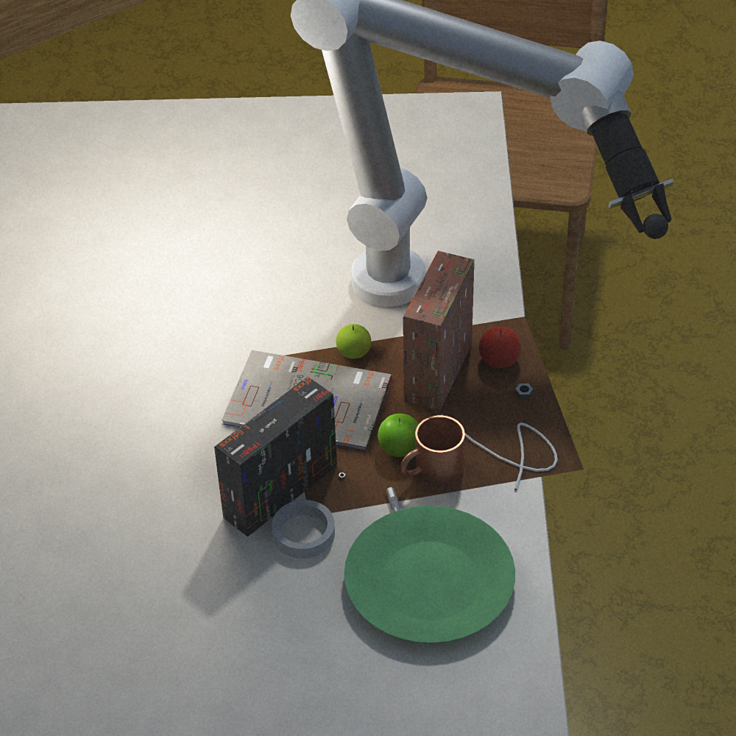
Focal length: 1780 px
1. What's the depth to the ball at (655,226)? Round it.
278 centimeters
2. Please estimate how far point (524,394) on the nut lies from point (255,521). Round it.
51 centimeters
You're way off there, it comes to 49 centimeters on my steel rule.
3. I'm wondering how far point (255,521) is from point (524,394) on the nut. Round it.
49 centimeters
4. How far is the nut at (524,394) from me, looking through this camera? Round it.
283 centimeters
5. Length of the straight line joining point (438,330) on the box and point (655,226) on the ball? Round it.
36 centimeters
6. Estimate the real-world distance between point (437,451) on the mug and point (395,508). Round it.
11 centimeters
